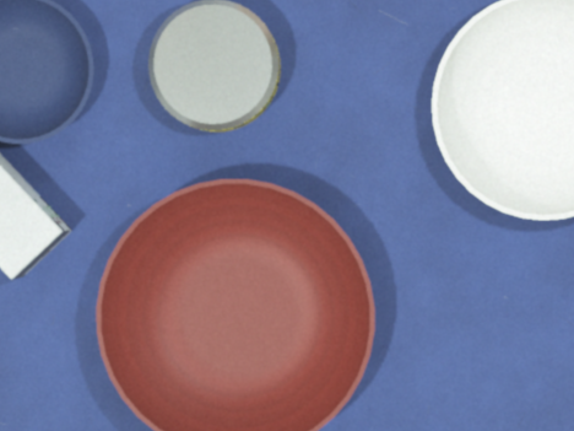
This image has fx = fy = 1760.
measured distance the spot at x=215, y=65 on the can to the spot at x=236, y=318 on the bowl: 0.17 meters
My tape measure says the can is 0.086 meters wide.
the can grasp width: 0.086 meters
